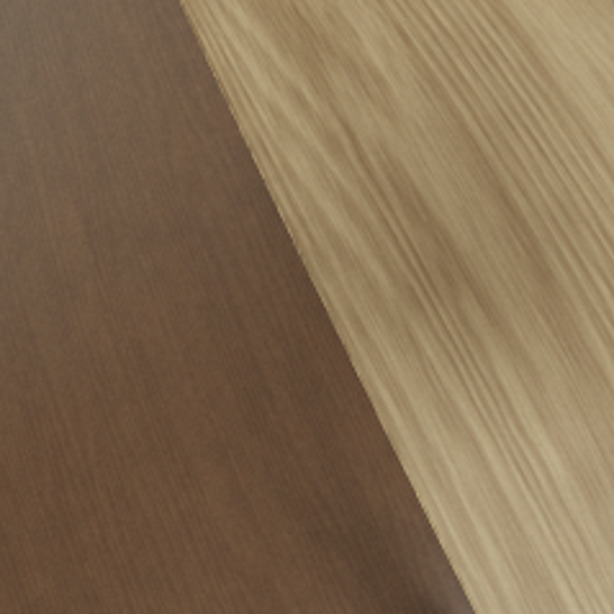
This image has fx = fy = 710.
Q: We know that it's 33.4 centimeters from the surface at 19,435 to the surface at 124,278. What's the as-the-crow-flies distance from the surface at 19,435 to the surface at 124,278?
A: Straight line: 33.4 centimeters.
